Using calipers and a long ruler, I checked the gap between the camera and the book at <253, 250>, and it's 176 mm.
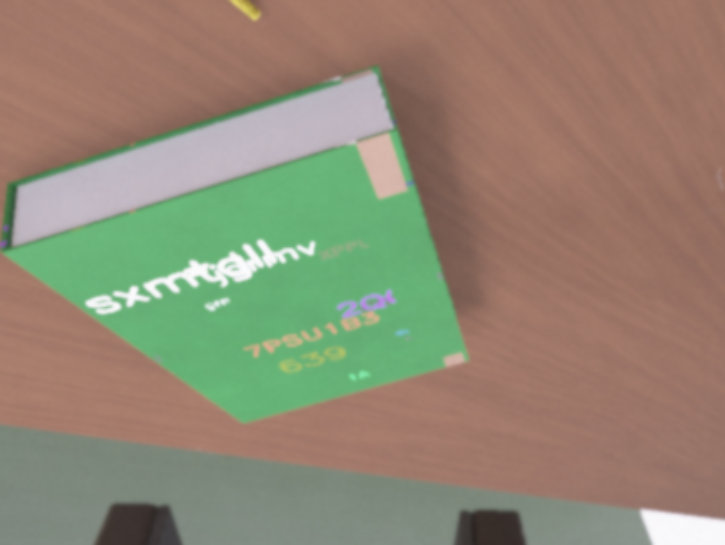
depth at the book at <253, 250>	176 mm
